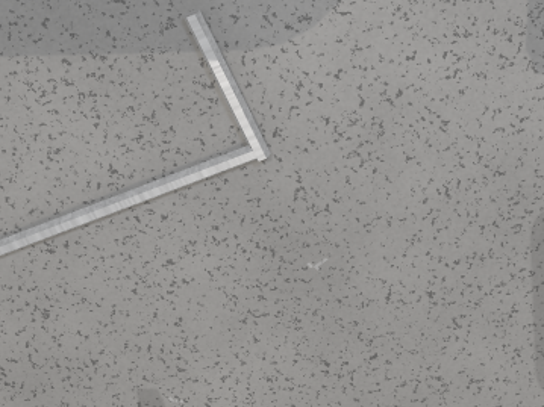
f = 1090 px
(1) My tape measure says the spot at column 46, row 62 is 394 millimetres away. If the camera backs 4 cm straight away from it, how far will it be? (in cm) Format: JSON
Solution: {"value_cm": 43.4}
